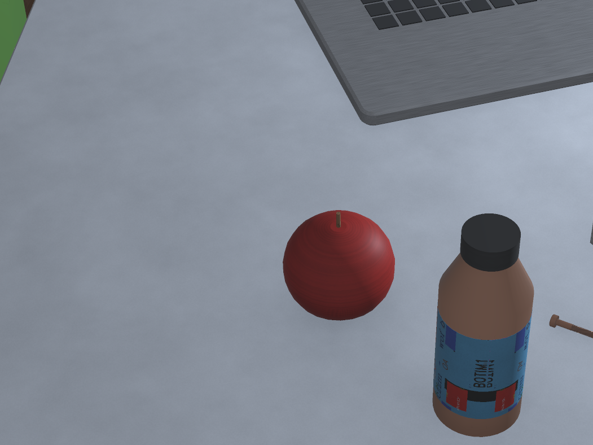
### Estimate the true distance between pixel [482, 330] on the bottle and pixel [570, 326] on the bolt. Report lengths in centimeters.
13

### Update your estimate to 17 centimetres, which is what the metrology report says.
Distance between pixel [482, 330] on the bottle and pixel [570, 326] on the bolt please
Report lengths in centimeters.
17

